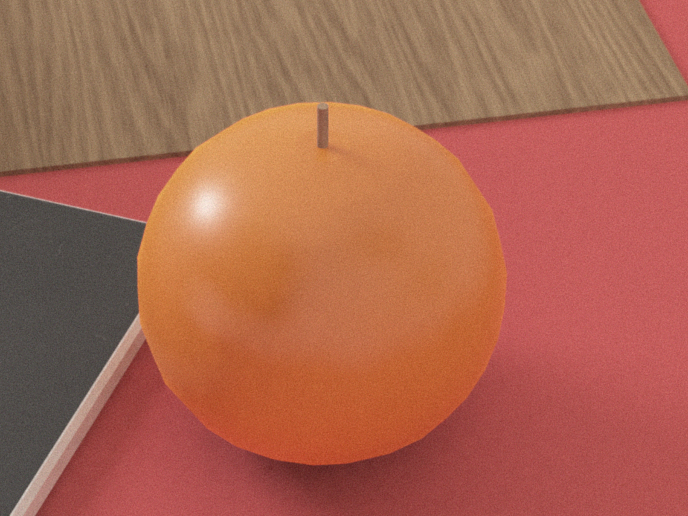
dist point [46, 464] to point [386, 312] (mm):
90
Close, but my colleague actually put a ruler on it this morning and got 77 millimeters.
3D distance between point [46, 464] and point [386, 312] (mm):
77
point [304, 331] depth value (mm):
413
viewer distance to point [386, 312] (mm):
415
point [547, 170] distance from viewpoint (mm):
532
